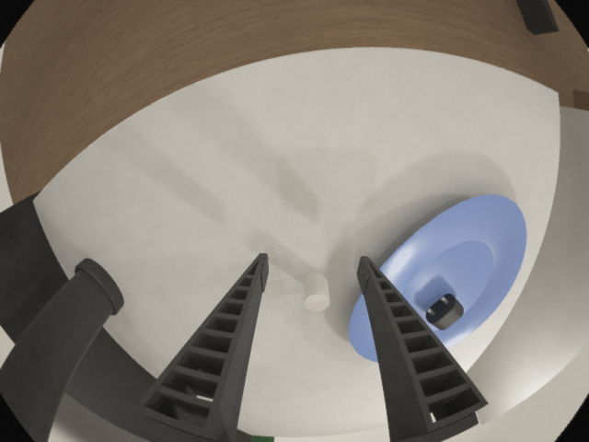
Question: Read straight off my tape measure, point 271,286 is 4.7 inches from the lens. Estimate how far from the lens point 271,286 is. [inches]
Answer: 4.7 inches

